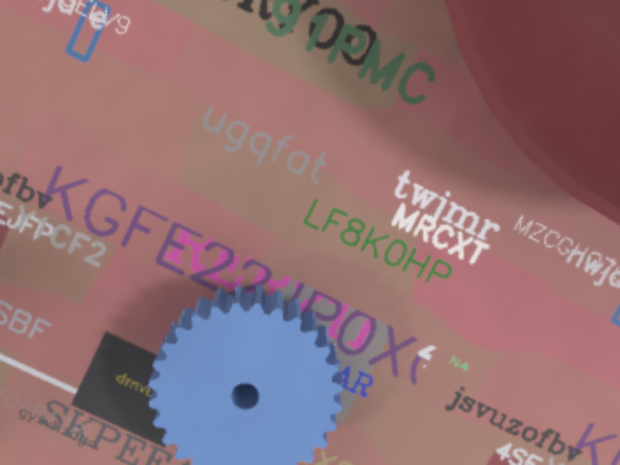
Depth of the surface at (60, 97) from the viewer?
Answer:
22 cm
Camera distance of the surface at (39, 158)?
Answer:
23 cm
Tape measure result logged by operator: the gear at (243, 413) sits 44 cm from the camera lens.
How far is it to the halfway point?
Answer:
22 cm
